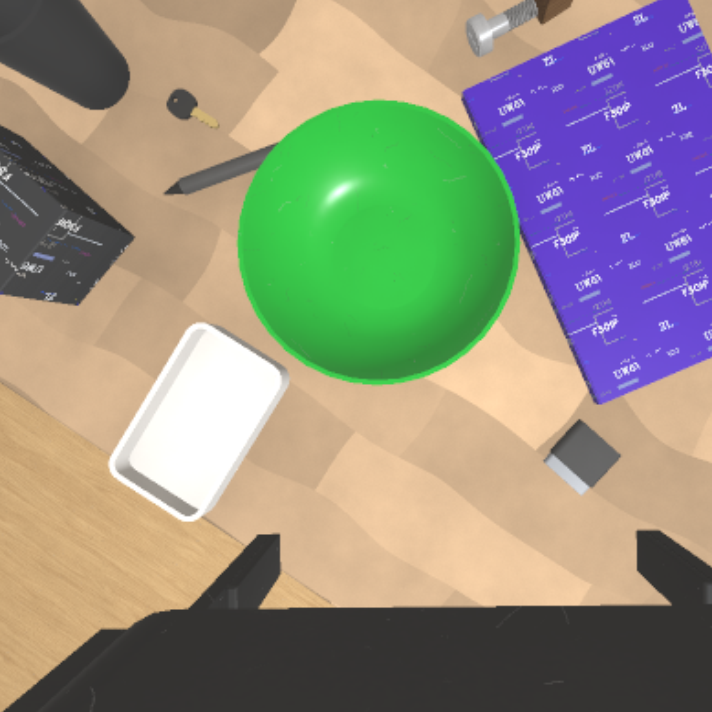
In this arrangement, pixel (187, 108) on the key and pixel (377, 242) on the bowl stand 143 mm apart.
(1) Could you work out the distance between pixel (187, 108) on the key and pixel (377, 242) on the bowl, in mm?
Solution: 143 mm
